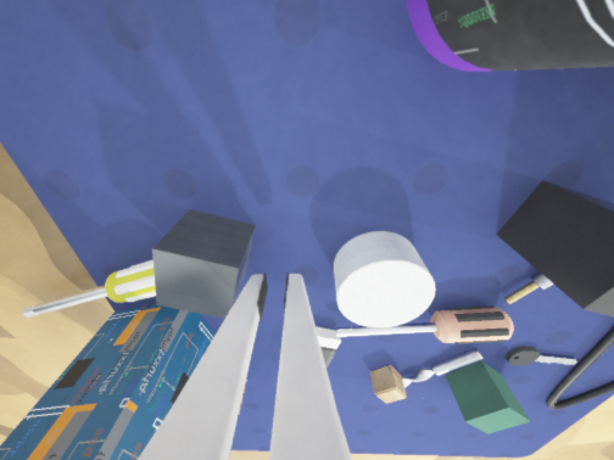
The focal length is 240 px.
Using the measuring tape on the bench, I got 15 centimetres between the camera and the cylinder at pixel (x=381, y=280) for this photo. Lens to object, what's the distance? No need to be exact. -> Depth: 15 centimetres.
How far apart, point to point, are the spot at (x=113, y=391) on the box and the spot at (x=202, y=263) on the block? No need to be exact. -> I get 11 centimetres.
